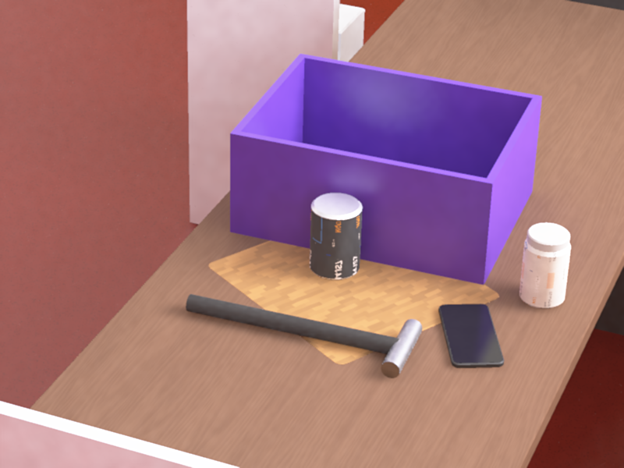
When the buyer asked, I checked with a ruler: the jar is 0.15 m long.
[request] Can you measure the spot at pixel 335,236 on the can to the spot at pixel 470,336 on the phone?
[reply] 0.3 m.
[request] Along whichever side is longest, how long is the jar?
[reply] 0.15 m.
